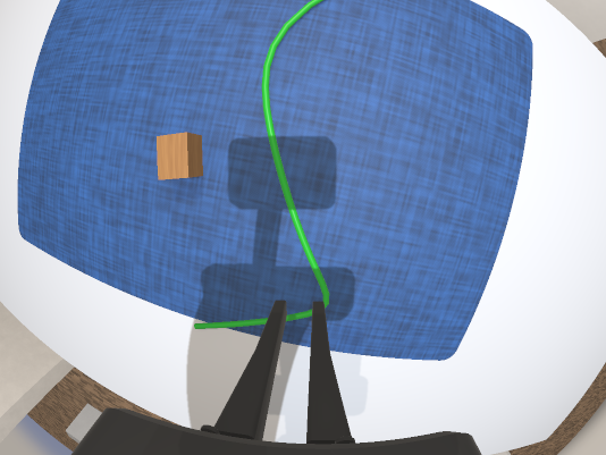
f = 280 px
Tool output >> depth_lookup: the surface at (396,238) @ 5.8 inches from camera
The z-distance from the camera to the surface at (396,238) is 5.8 inches.
